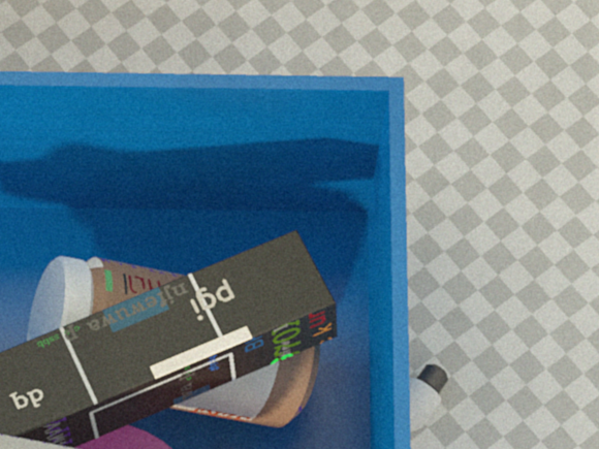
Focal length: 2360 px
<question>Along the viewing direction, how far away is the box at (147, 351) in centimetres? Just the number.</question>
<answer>114.4</answer>
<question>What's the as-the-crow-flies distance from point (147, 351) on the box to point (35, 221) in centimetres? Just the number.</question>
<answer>19.7</answer>
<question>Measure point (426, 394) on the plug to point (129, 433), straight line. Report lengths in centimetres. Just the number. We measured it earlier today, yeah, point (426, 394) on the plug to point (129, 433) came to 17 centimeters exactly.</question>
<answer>17</answer>
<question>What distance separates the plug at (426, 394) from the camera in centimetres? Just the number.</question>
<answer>129.9</answer>
